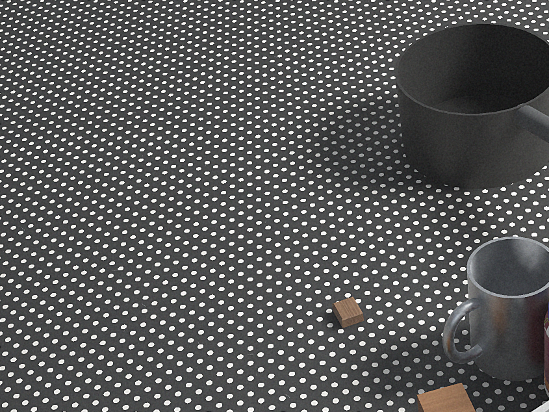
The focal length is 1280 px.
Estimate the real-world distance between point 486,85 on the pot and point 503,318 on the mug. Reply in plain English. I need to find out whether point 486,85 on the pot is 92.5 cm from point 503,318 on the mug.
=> 43 cm
